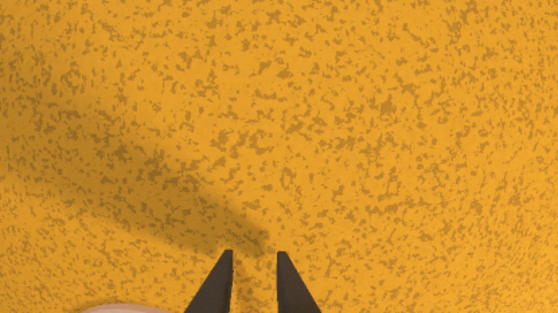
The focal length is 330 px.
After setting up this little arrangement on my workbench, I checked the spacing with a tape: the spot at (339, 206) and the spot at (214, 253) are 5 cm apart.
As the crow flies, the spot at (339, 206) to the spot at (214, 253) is 5 cm.
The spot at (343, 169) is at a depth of 11 cm.
